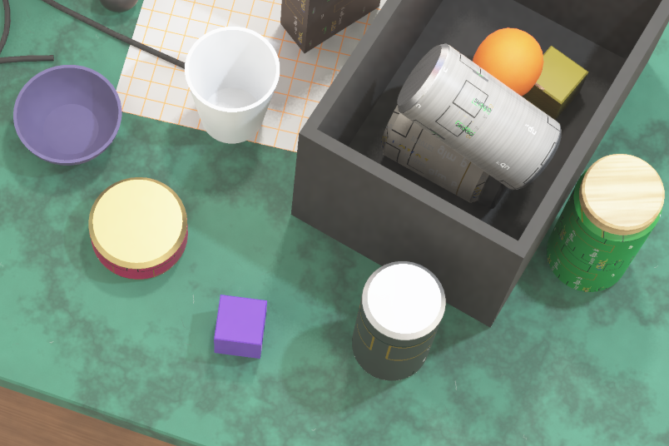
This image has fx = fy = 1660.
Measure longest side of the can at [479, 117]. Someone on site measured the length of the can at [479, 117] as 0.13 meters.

Using the given value, 0.13 meters.

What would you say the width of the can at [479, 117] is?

0.06 meters wide.

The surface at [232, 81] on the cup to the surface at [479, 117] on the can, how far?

Straight line: 0.27 meters.

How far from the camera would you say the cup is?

Depth: 1.48 meters.

